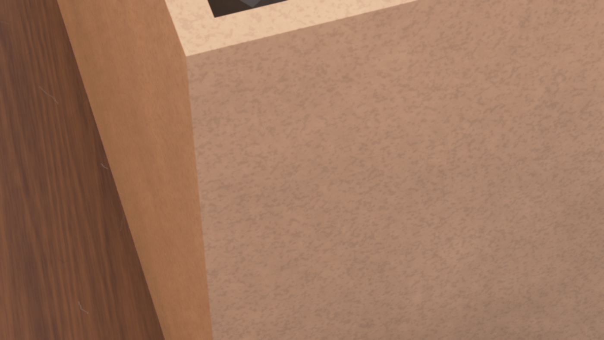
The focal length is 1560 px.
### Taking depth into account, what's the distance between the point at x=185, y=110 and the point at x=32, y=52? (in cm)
28.9 centimeters

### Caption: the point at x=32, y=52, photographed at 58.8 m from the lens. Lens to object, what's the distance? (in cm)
58.8 m can't be right. It looks like about 58.8 centimeters.

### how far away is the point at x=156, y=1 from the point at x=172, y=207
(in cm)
Around 8.3 centimeters, point to point.

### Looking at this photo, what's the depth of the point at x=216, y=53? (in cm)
Roughly 29.2 centimeters from the viewpoint.

